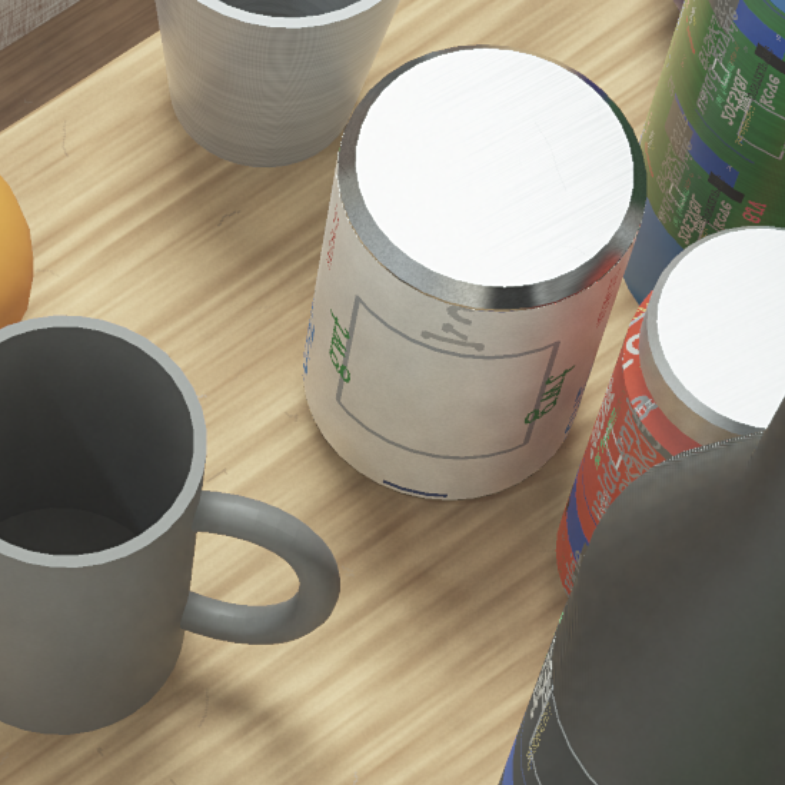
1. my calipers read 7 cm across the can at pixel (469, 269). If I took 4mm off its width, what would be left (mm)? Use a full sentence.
That would be 66mm.
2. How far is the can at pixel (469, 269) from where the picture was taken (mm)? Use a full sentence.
The camera depth at the can at pixel (469, 269) is 764mm.
